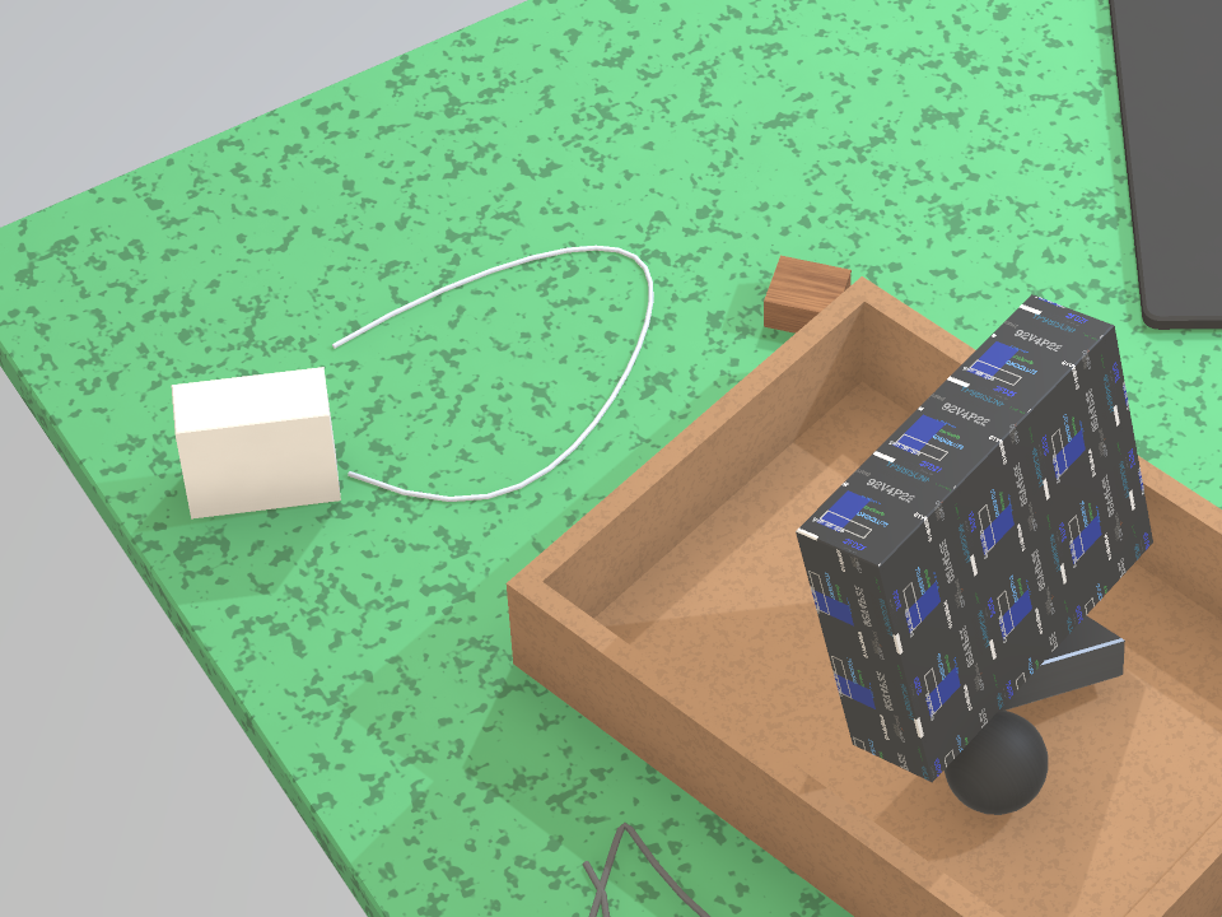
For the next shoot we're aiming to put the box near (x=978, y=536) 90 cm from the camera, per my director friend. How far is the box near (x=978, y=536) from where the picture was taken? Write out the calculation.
Real size ≈ 22.6 cm
Endpoints: (837, 686), (1123, 375)
Size in pixels = √((1123 − 837)² + (686 − 375)²) = 423 px
Focal length ≈ 3770 px
Depth = focal length × real size ÷ size in pixels = 3770 × 22.6 ÷ 423 = 201.4 cm
